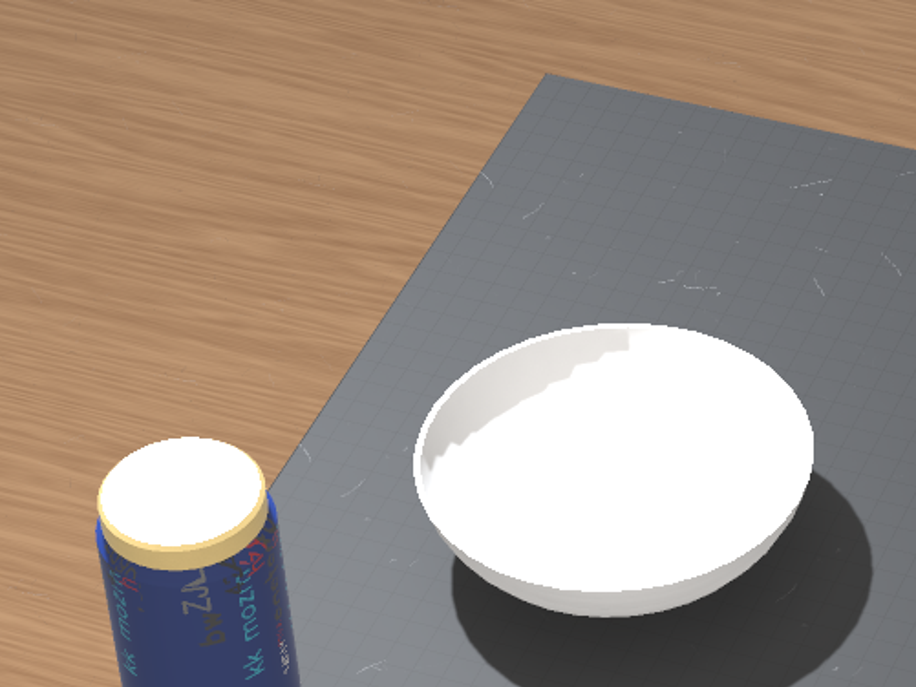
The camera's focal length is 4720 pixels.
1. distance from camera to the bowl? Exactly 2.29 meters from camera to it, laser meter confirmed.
2.29 meters
